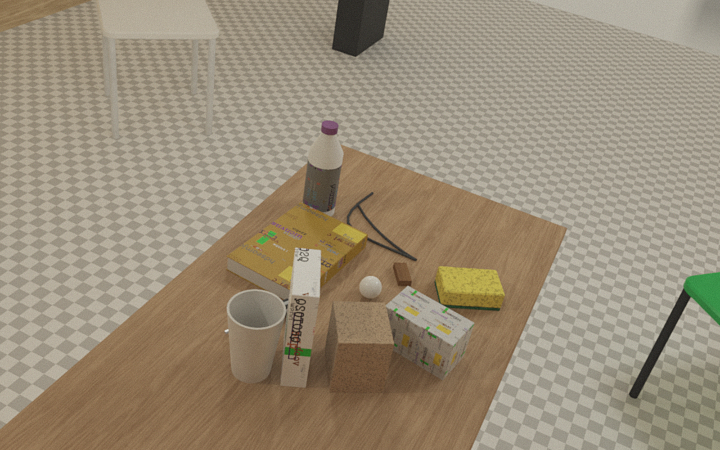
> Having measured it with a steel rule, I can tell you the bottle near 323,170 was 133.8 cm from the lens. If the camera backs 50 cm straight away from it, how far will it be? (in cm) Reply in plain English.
That would be 183.8 cm.
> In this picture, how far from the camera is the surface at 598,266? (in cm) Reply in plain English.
The distance between the lens and the surface at 598,266 is 287.3 cm.
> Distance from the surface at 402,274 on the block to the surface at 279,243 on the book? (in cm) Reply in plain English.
Straight-line distance, the surface at 279,243 on the book to the surface at 402,274 on the block: 21.3 cm.
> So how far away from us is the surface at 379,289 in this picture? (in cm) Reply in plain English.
The surface at 379,289 sits 122.4 cm from the camera.
